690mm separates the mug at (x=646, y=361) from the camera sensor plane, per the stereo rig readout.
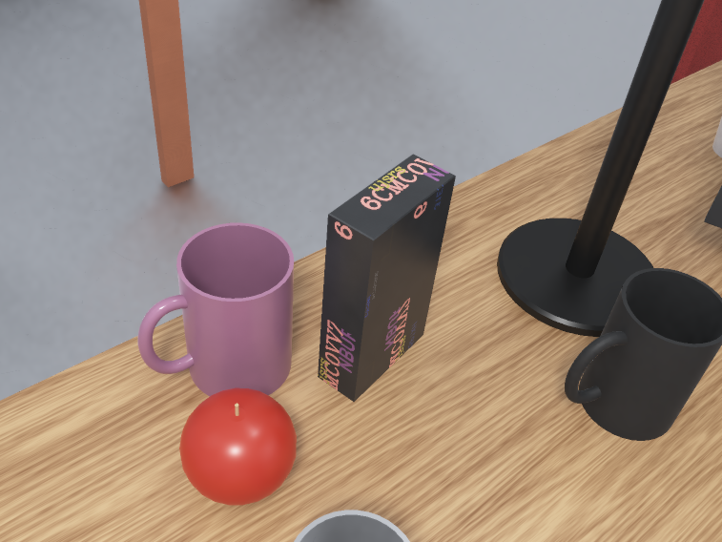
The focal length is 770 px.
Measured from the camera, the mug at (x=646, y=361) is 690mm away.
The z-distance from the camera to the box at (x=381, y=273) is 664mm.
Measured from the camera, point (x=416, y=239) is 690mm away.
